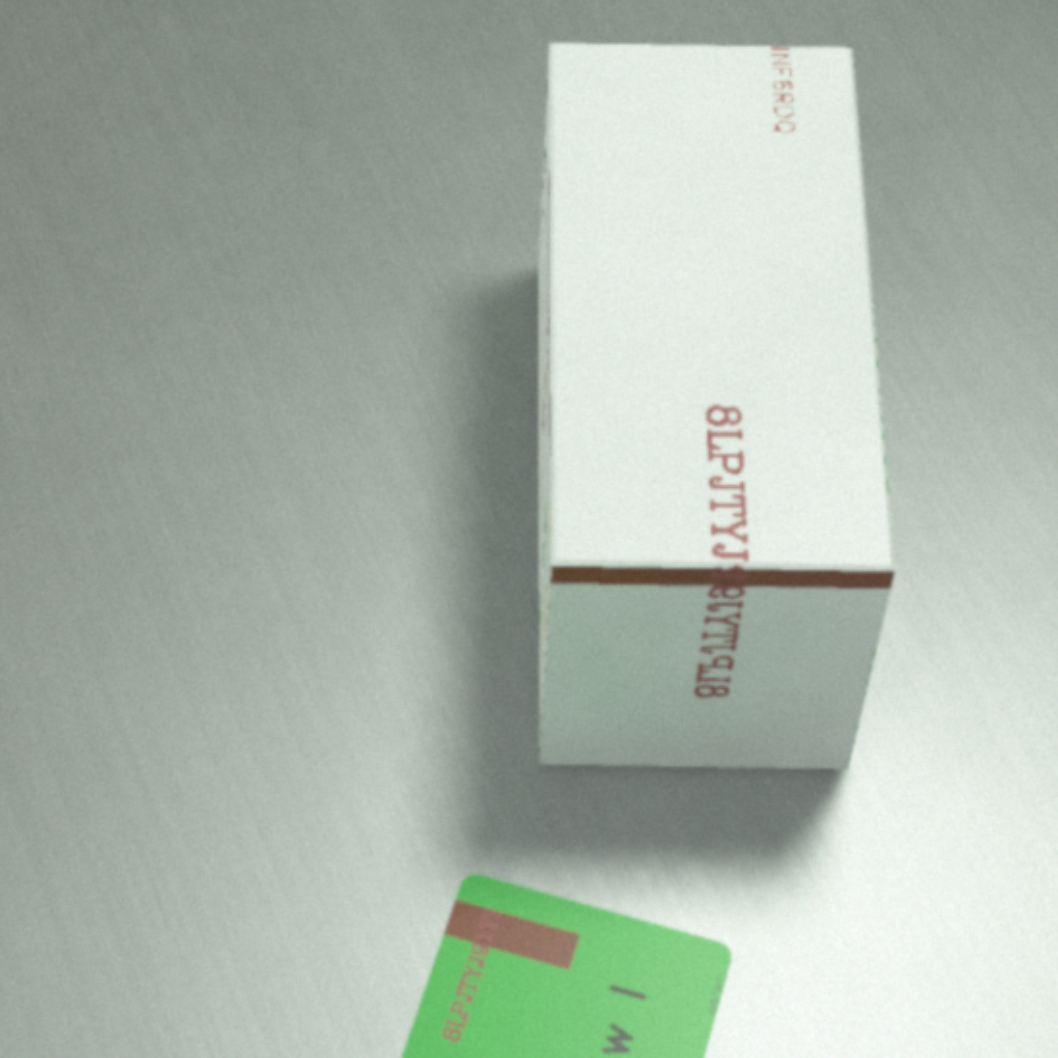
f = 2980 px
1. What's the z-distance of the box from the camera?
Approx. 21.7 inches
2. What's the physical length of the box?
Approx. 5.7 inches
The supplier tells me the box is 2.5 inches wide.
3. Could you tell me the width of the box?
2.5 inches
